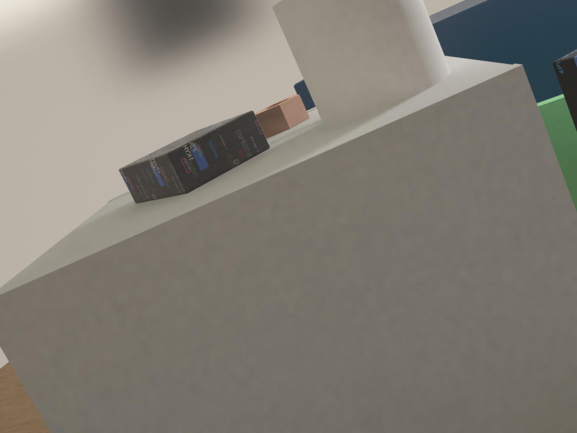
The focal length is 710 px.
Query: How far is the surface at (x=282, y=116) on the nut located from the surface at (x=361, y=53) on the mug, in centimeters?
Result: 14.6 cm
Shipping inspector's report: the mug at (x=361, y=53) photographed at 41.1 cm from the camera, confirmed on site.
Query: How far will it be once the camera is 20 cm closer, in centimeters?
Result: 21.1 cm
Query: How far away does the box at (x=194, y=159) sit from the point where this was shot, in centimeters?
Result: 45.5 cm
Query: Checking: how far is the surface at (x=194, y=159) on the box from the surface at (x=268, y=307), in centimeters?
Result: 12.1 cm
